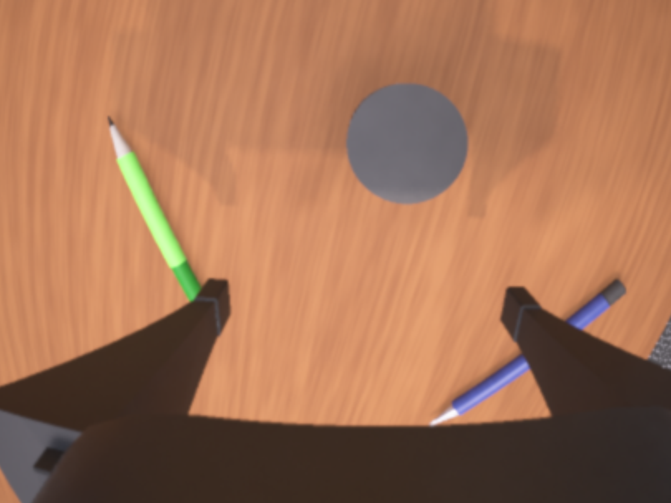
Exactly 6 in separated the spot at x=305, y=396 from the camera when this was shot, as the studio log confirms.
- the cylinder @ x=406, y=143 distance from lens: 4 in
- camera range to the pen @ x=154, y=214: 5 in
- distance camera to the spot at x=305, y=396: 6 in
